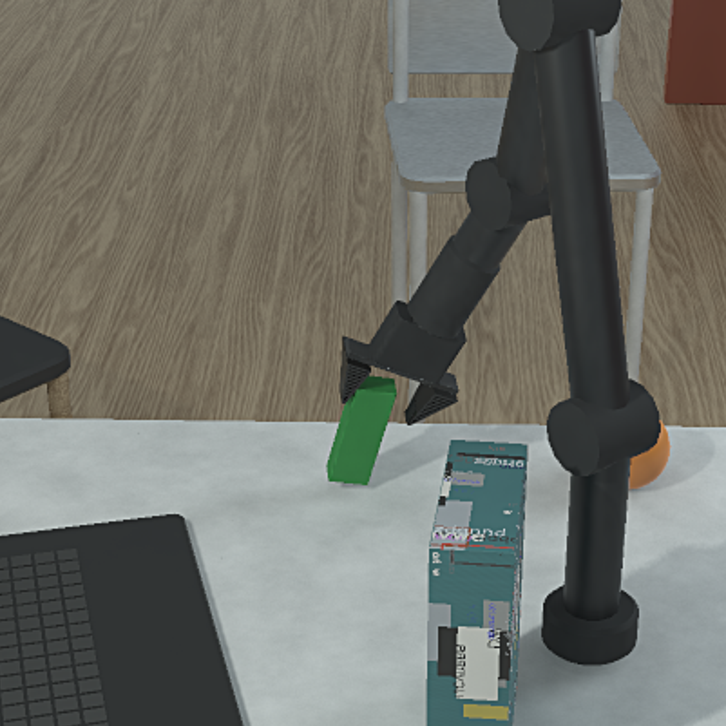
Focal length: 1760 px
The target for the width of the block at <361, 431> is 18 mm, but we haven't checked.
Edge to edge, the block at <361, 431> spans 41 mm.
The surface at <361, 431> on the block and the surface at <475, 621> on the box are 440 mm apart.
